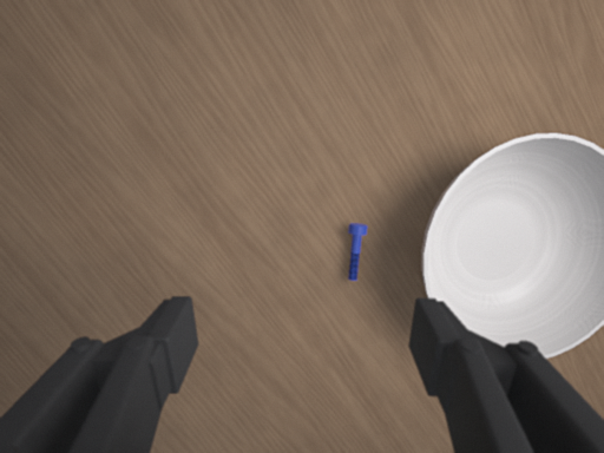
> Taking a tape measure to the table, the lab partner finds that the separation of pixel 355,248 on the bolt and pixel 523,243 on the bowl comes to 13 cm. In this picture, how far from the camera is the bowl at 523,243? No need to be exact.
It's 25 cm away.
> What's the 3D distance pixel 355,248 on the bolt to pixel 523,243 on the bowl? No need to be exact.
It comes to 13 cm.
